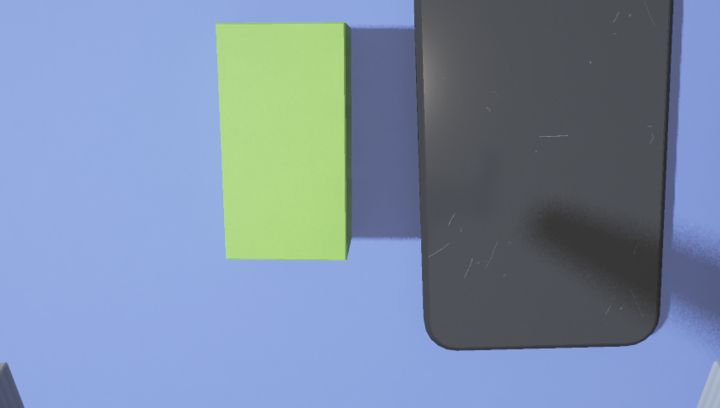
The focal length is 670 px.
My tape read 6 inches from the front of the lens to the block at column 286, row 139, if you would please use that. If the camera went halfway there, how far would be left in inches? 3
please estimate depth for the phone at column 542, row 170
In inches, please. 6.6
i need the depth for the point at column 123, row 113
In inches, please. 7
